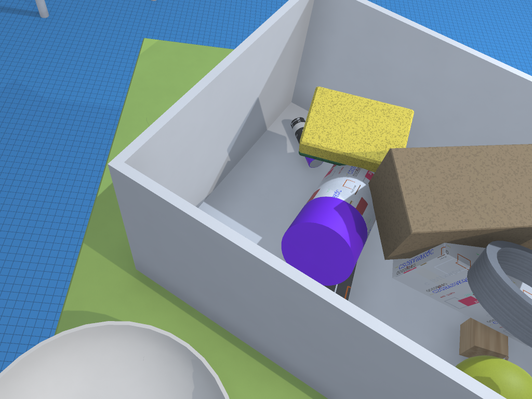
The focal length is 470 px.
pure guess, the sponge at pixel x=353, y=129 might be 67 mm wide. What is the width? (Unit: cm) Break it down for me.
Distance from the camera ≈ 41.9 cm
Opposite edges: (347, 165), (364, 98)
Size in pixels = √((364 − 347)² + (165 − 98)²) = 69 px
True size = distance from the camera × size in pixels / focal length = 41.9 × 69 / 470 = 6.2 cm
